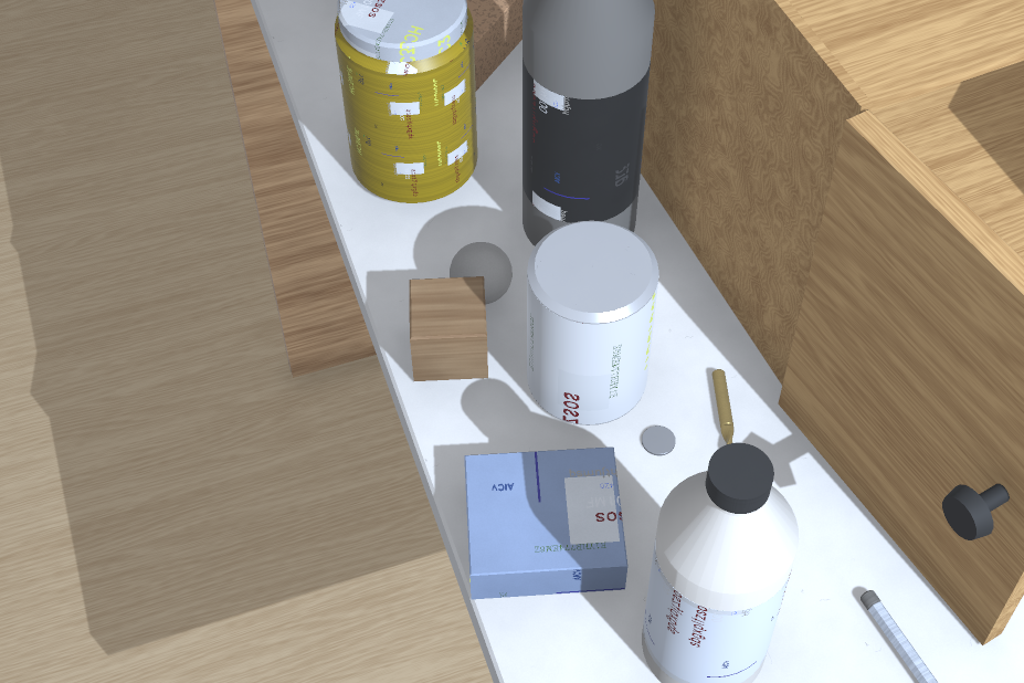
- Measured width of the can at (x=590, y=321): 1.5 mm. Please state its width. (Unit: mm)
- 1.5 mm can't be right. It looks like about 71 mm.
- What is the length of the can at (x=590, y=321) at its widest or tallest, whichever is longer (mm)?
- 125 mm
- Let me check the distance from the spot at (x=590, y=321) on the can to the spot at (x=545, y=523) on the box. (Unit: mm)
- 115 mm
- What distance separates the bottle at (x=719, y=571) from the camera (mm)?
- 704 mm
